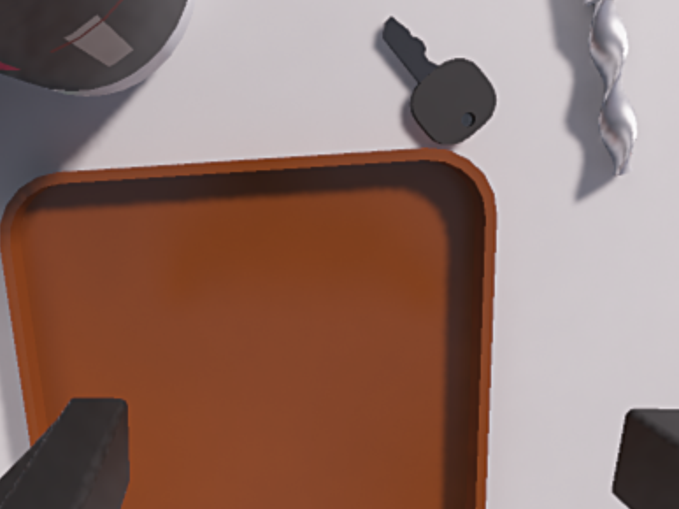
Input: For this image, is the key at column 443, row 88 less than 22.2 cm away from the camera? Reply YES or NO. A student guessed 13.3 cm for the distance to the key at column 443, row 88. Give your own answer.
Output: YES.
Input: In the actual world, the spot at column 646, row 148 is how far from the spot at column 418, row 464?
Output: It's about 11.5 cm.
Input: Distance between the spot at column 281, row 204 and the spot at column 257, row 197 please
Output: I'd say 0.7 cm.
